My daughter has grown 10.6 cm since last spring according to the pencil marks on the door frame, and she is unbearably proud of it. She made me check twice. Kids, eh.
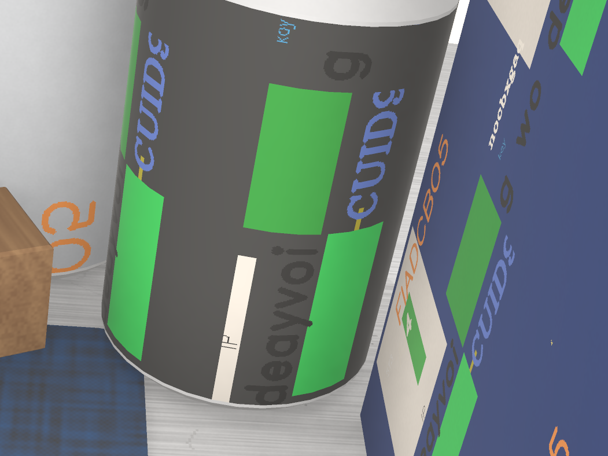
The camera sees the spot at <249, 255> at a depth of 26.2 cm.
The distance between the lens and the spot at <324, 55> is 23.9 cm.
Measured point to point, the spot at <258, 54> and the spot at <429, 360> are 7.3 cm apart.
